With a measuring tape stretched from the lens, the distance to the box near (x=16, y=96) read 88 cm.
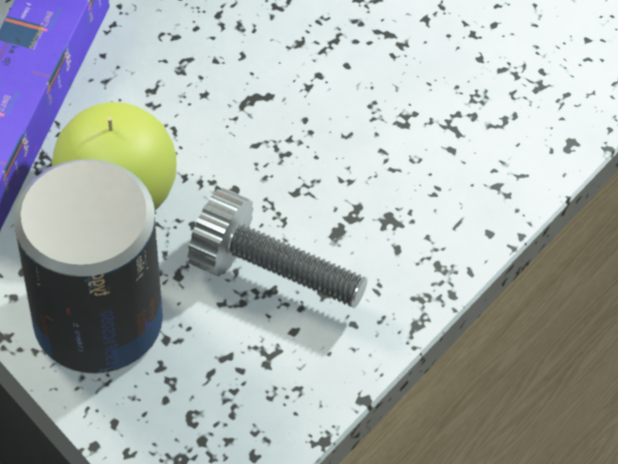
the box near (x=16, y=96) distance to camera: 88 cm
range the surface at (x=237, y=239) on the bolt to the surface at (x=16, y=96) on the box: 11.8 cm
